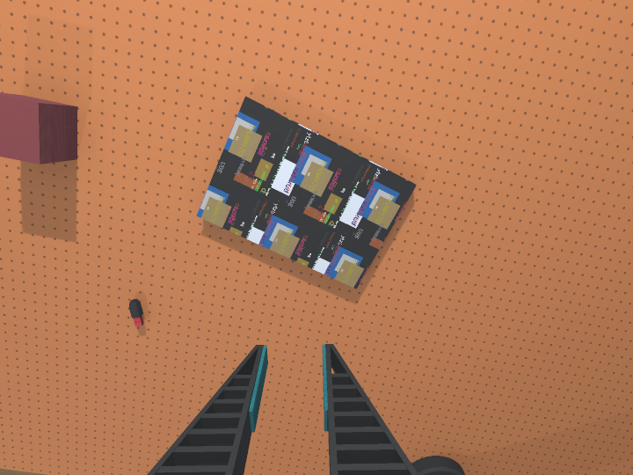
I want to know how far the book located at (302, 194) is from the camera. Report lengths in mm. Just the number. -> 360
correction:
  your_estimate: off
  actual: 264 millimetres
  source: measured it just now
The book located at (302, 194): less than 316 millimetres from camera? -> Yes
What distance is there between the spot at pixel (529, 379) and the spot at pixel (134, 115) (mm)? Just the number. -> 403
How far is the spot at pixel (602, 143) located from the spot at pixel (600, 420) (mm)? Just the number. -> 267
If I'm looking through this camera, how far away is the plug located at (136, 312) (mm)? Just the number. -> 293
